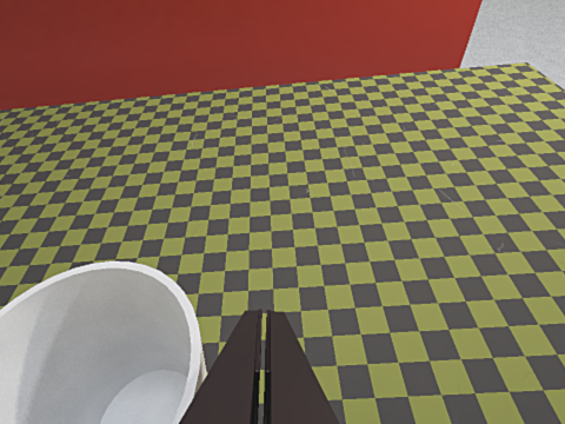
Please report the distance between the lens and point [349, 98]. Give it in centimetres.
37 centimeters
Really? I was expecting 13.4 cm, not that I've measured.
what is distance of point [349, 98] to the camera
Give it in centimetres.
37 centimeters
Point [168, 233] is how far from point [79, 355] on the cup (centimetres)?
11.3 centimeters
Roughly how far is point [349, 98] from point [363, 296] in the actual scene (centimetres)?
24.4 centimeters
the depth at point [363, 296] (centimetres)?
20.4 centimeters
